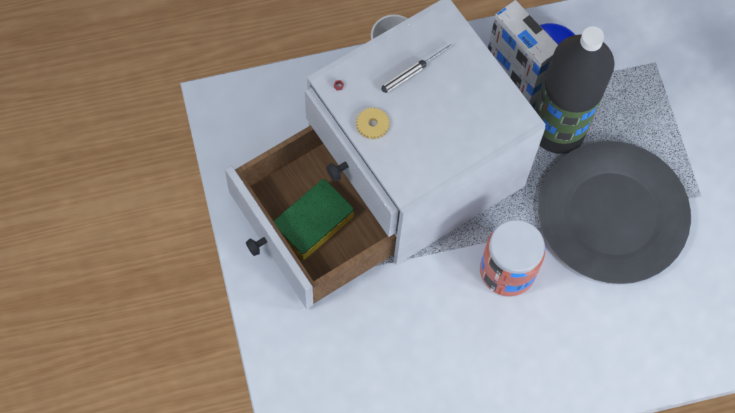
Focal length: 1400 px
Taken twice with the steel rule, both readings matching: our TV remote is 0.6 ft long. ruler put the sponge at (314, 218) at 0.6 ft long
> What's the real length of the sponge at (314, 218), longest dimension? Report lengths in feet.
0.6 ft
